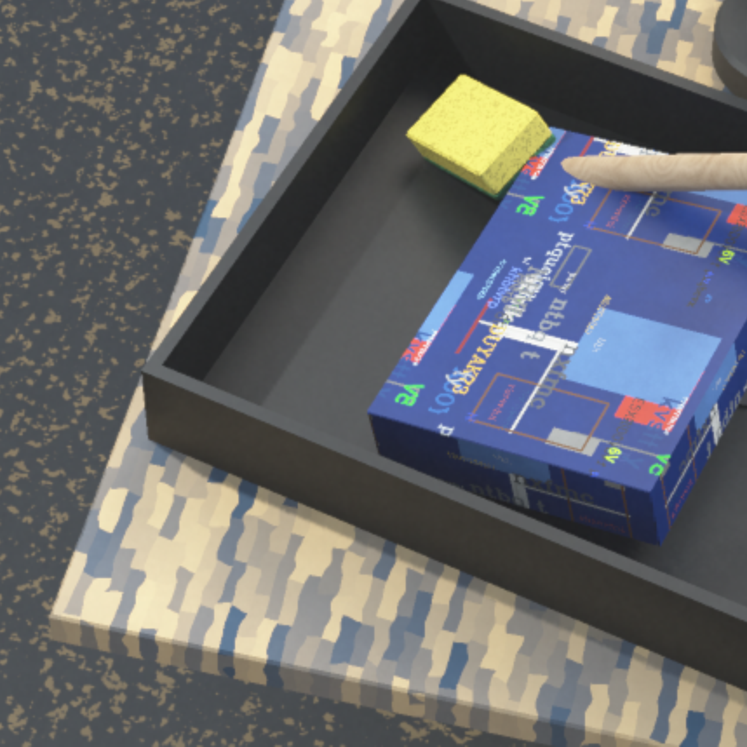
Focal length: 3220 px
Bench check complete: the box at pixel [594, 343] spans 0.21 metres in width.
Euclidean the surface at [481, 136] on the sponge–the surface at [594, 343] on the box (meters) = 0.2
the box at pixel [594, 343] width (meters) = 0.21
